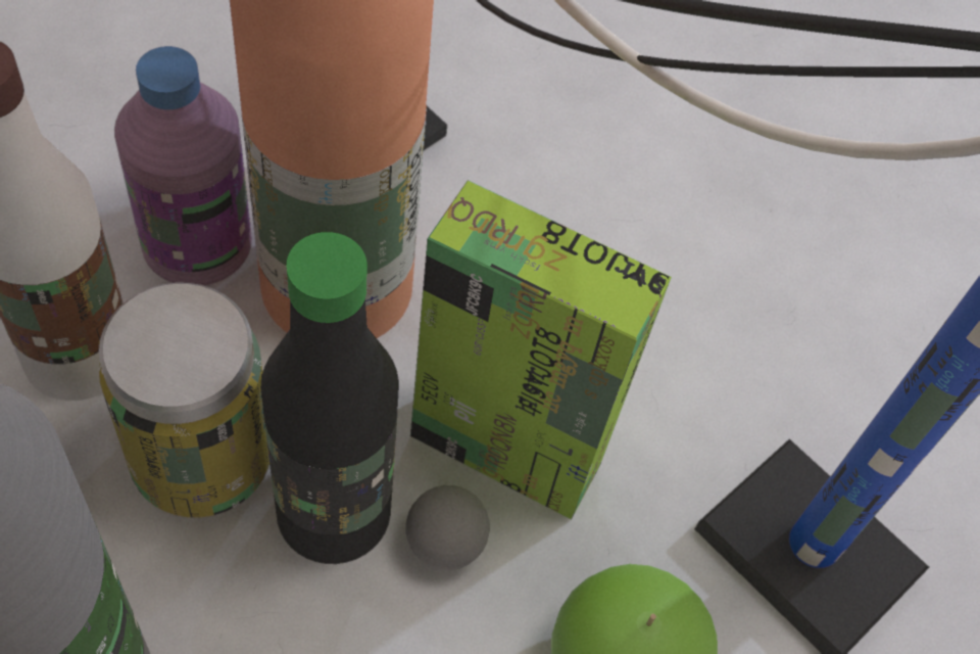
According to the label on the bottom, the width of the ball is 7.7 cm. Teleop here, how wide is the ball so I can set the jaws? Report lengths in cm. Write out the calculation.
Actual size ≈ 7.7 cm, as given
So the width is 7.7 cm.
